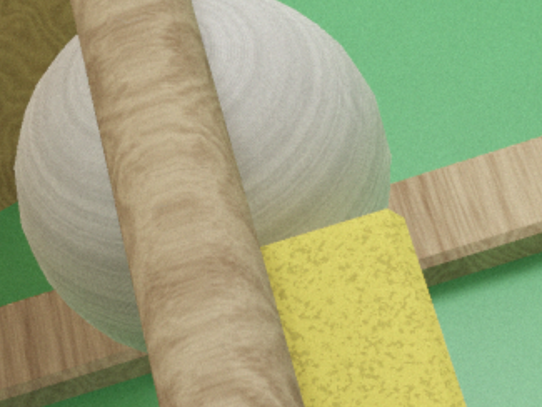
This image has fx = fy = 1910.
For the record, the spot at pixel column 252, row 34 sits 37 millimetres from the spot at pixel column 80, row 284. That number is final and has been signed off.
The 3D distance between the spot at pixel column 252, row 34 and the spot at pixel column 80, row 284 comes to 37 millimetres.
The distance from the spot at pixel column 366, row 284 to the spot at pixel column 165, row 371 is 32 millimetres.
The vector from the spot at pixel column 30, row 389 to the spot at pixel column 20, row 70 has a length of 63 millimetres.
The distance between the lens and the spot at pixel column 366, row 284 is 204 millimetres.
